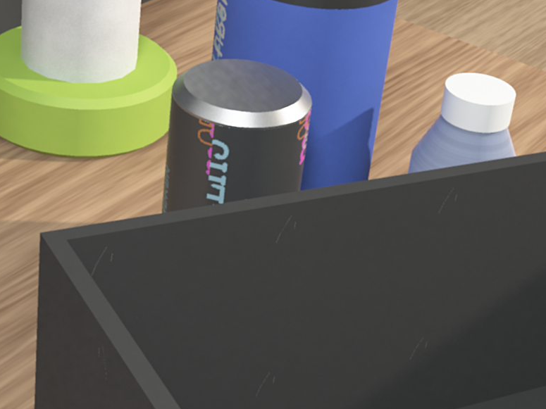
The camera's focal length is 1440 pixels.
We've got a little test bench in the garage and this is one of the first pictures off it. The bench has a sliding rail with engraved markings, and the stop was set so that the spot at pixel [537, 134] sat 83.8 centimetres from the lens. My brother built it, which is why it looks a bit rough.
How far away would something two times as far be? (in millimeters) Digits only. 1676
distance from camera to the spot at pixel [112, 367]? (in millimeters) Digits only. 423
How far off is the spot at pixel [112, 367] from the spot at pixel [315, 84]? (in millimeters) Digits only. 205
